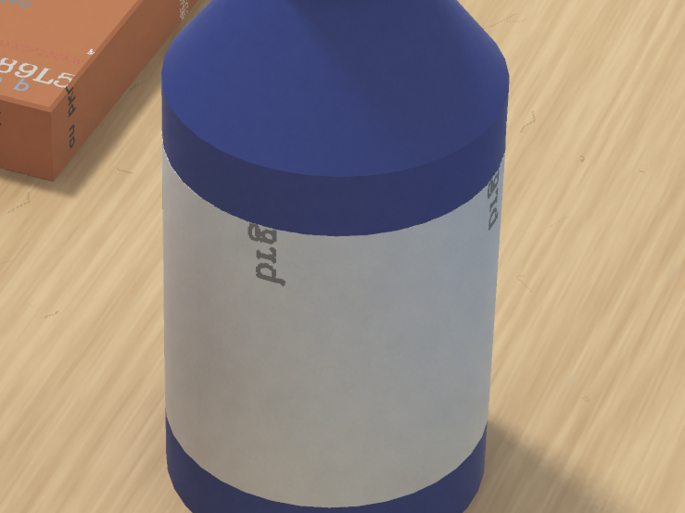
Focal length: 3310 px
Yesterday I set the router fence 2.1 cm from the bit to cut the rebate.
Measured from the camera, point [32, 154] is 77 cm away.
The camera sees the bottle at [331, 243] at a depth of 62.3 cm.
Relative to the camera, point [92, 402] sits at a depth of 71.1 cm.
